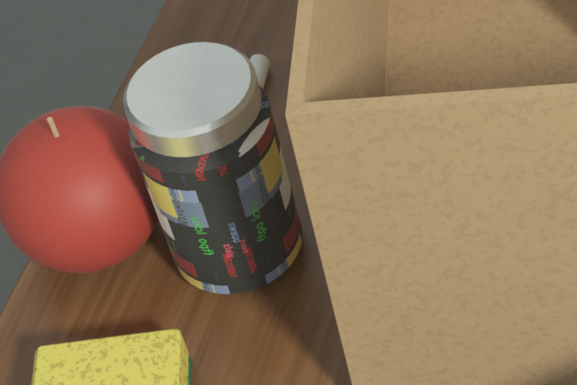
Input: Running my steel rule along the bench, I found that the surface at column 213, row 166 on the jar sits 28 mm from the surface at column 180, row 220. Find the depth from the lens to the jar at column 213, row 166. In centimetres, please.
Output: about 39.5cm
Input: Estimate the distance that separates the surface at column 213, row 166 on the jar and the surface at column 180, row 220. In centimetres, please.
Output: 2.8cm
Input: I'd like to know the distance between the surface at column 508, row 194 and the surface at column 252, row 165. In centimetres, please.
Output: about 9.8cm
